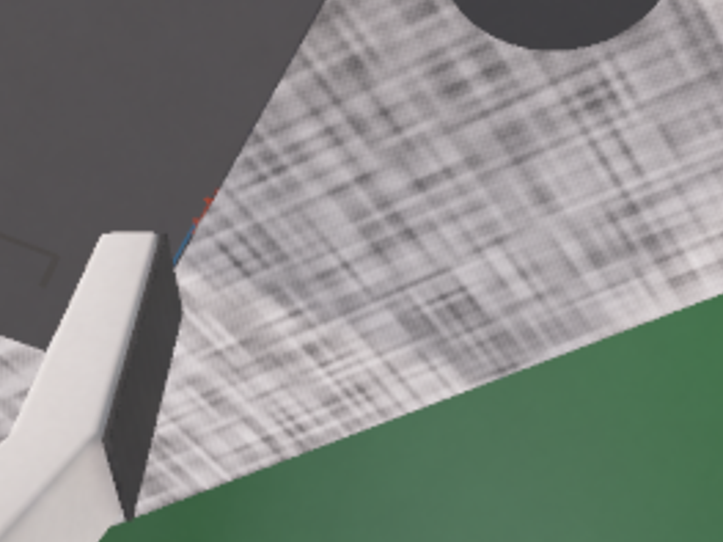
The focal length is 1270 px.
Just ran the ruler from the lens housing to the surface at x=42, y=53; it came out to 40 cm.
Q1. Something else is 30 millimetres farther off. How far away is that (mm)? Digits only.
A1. 430

